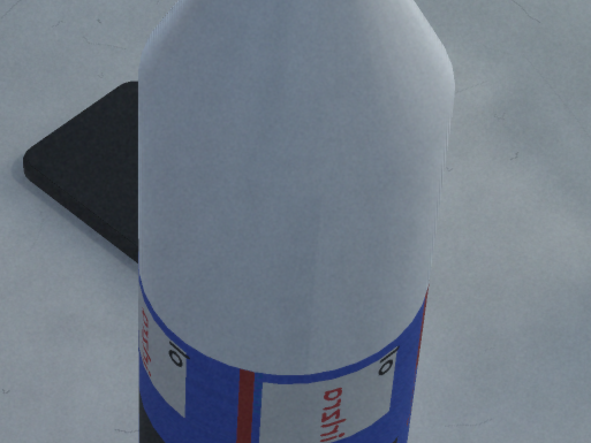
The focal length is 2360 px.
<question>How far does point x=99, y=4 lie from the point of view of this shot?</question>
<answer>1.006 metres</answer>
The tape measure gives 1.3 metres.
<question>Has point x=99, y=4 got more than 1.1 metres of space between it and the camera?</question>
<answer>yes</answer>
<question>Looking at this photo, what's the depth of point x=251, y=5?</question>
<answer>0.789 metres</answer>
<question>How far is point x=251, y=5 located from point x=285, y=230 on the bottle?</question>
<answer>0.083 metres</answer>
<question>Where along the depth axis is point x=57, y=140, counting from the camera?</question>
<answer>1.215 metres</answer>
